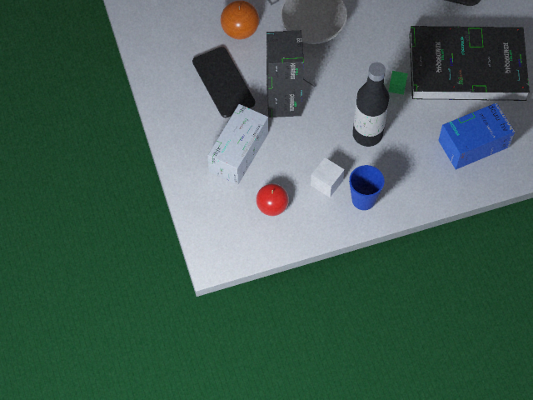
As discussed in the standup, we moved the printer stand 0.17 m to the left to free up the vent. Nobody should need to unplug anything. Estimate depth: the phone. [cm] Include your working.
Actual span ≈ 7.5 cm
Edge pixels: (207, 90), (239, 73)
Apparent span = sqrt((239 - 207)^2 + (90 - 73)^2) = 36 px
Focal length ≈ 1220 px
Distance from the camera = focal length * actual span / apparent span = 1220 * 7.5 / 36 = 254.2 cm
